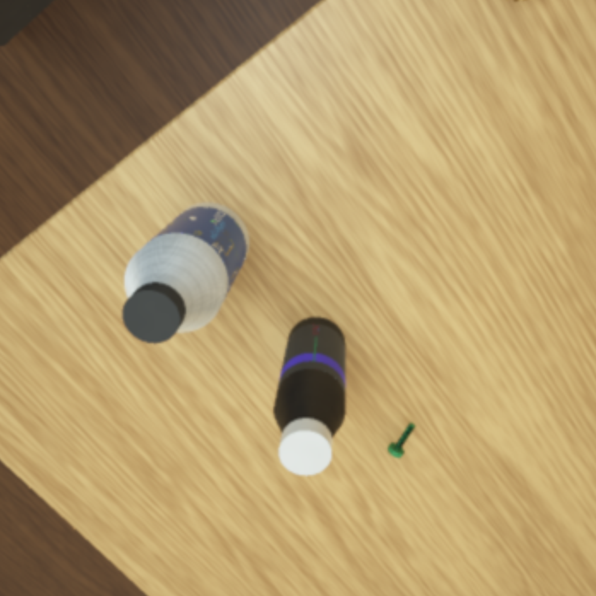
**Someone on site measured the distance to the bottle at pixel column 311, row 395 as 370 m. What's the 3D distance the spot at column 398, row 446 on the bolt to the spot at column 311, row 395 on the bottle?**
166 millimetres or so.

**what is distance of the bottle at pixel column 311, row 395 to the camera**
I think there's been a mix-up: it looks like 370 millimetres, not 370 m.

